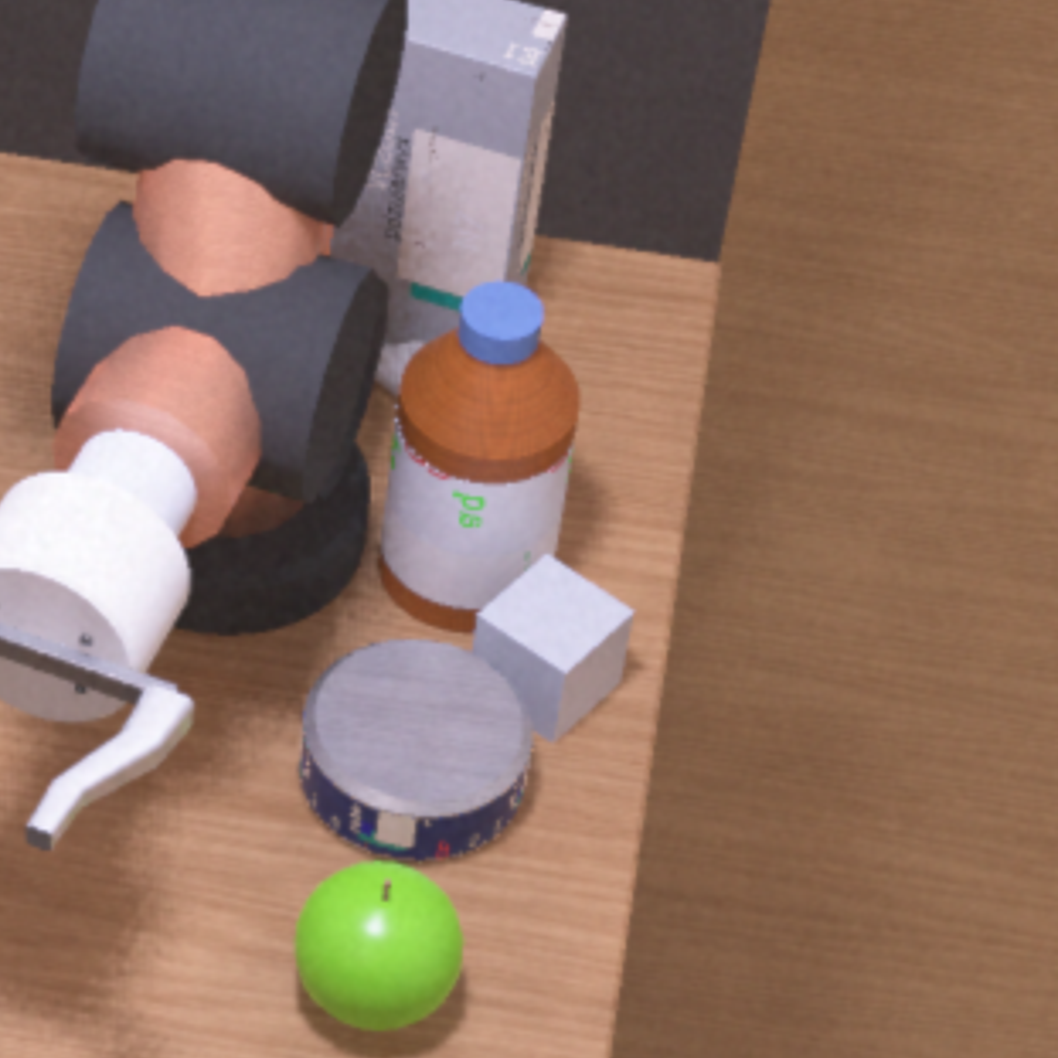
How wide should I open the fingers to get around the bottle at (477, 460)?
0.07 m
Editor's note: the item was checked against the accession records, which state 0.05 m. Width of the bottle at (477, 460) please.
Using the given value, 0.05 m.
